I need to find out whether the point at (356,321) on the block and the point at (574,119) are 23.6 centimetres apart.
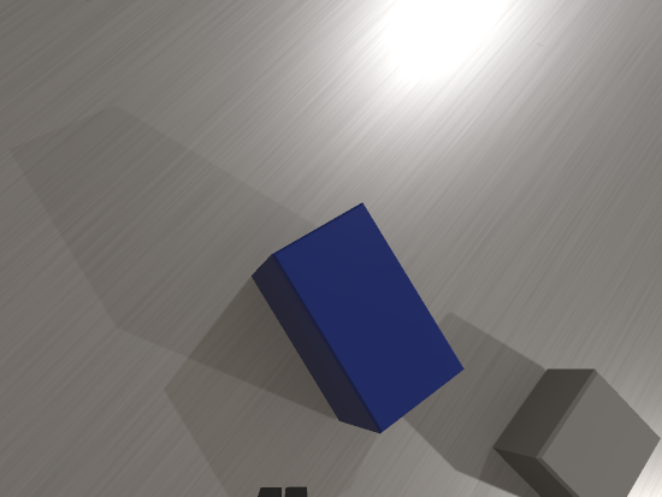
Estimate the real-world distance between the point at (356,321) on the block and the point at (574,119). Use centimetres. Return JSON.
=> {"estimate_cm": 18.6}
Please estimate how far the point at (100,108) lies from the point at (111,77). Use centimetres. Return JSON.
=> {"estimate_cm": 1.4}
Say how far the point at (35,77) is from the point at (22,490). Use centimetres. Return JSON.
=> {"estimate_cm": 15.3}
